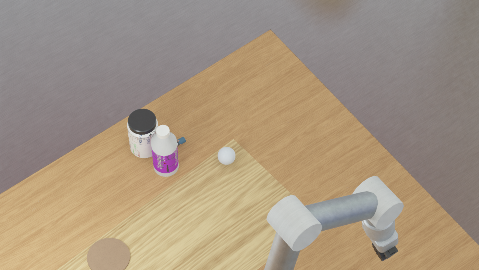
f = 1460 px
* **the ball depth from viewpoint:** 3.39 m
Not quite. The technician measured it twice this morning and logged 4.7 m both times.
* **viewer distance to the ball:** 4.7 m
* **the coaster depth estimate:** 4.56 m
